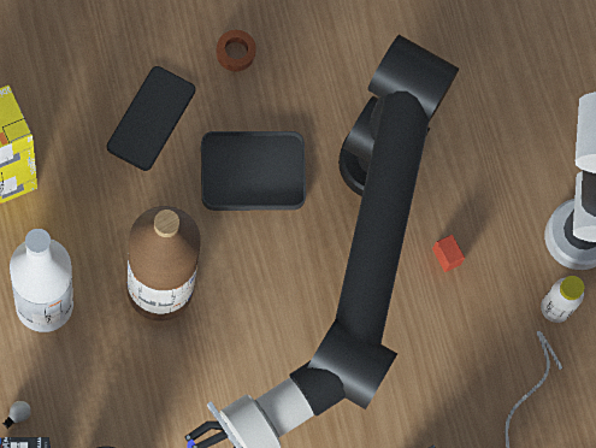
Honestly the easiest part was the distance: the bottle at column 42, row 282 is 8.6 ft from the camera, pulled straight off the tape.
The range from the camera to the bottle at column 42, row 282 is 8.6 ft.
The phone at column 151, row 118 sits 9.5 ft from the camera.
